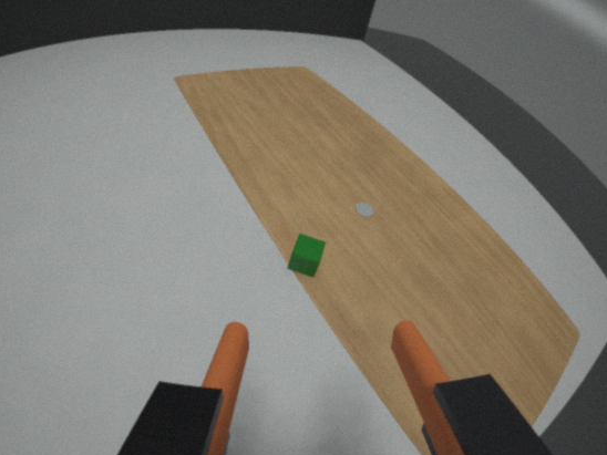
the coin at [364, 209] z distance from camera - 13.9 inches
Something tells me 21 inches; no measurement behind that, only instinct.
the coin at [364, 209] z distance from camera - 13.9 inches
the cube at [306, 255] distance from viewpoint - 10.5 inches
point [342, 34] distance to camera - 34 inches
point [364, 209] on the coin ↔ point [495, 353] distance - 8.2 inches
